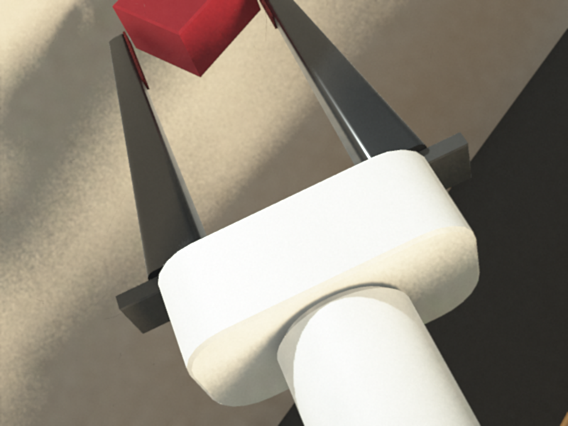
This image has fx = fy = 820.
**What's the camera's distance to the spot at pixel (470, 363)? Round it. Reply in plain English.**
1.31m from the camera.

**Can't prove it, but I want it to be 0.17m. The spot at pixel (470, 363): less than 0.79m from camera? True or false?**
false

